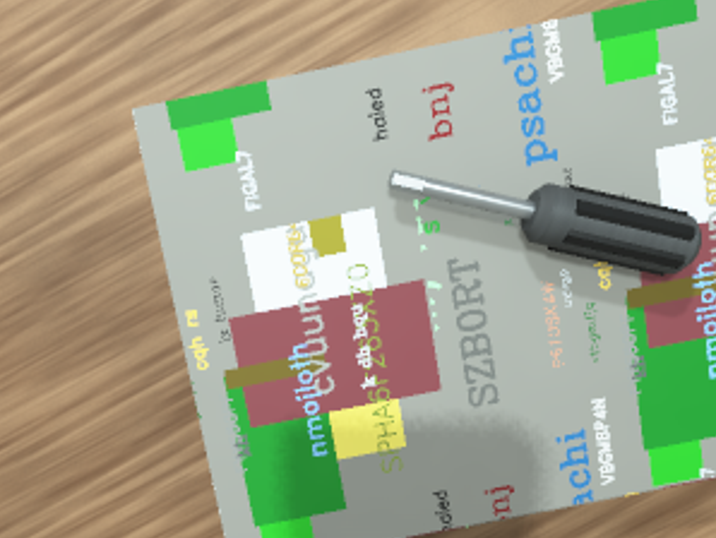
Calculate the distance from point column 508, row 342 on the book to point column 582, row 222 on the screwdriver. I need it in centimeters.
4.6 cm

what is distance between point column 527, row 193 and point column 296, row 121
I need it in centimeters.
7.8 cm

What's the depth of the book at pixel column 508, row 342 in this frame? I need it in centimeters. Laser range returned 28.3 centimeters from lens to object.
28.3 cm

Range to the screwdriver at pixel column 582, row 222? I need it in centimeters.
26.3 cm

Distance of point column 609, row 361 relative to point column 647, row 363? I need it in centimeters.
1.4 cm

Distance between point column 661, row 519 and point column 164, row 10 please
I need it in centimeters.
27.7 cm

